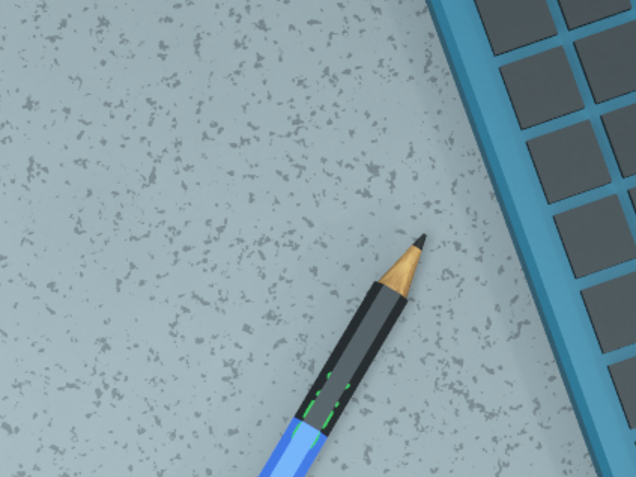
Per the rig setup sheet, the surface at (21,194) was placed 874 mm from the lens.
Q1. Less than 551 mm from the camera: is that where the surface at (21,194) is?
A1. No.

